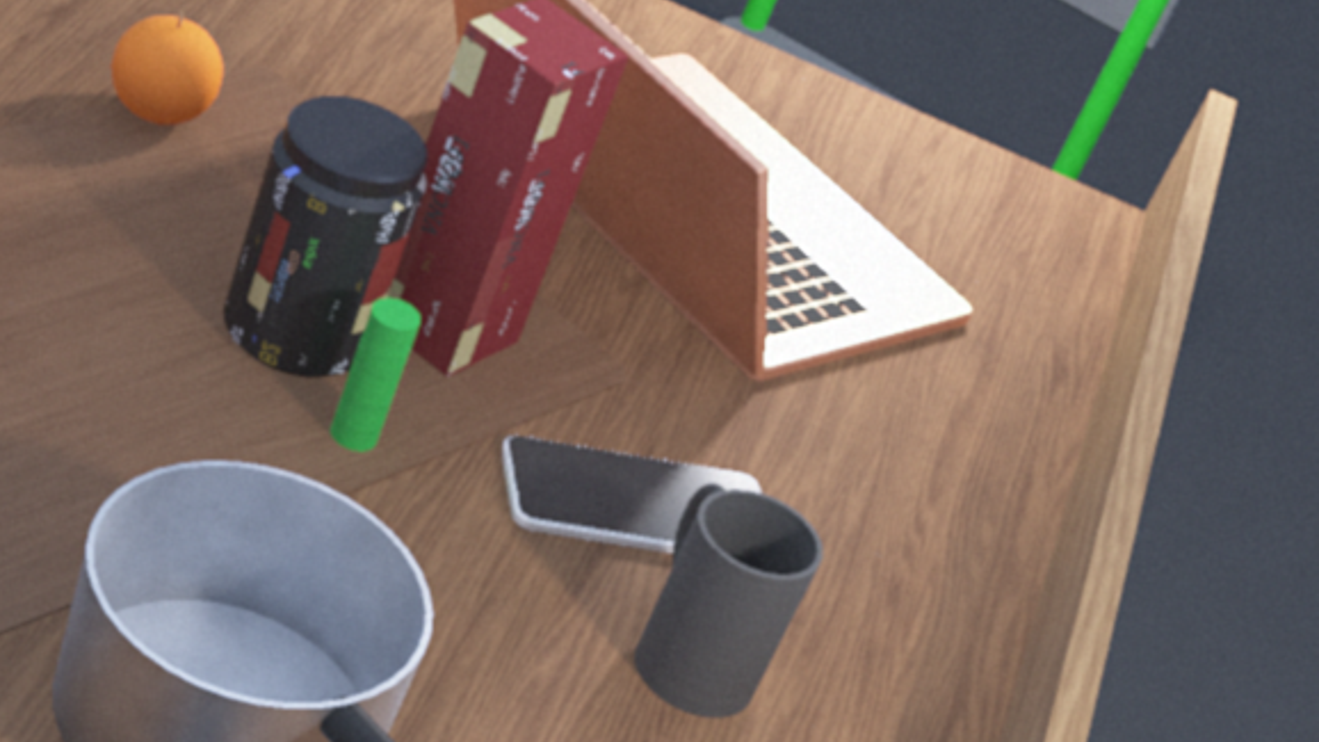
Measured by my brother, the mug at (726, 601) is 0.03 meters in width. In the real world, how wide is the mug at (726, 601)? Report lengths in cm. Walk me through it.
Physical size ≈ 3.0 cm (given)
Answer: 3.0 cm
